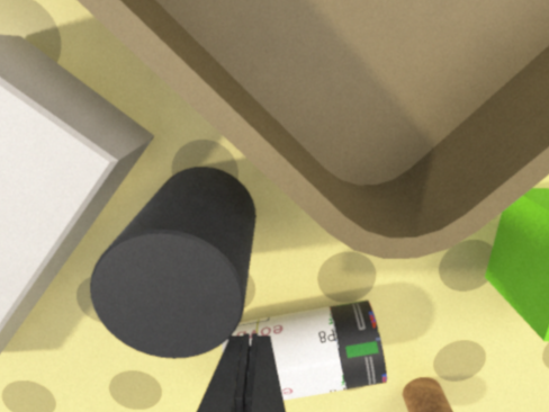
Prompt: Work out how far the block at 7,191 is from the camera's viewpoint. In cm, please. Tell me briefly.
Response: That's 11 centimetres.

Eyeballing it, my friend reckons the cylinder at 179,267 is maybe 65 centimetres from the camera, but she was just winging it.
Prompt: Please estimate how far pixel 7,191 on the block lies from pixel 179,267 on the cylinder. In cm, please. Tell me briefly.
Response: 6 centimetres or so.

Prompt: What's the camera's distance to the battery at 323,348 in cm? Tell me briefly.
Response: The camera is 15 centimetres from the battery at 323,348.

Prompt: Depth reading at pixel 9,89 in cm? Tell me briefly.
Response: Roughly 11 centimetres from the viewpoint.

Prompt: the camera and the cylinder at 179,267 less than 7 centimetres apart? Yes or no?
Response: No

